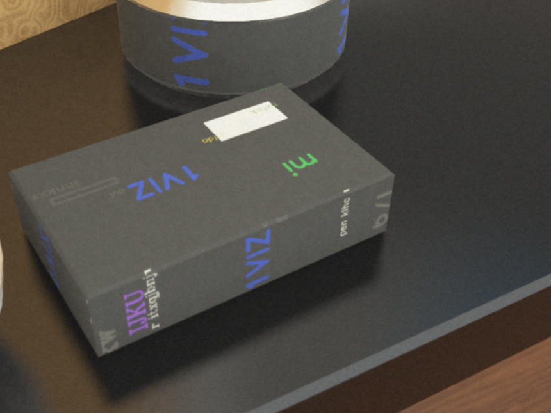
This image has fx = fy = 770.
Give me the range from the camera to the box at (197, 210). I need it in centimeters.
19
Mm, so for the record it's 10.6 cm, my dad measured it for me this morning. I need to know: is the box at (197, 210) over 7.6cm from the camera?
Yes.
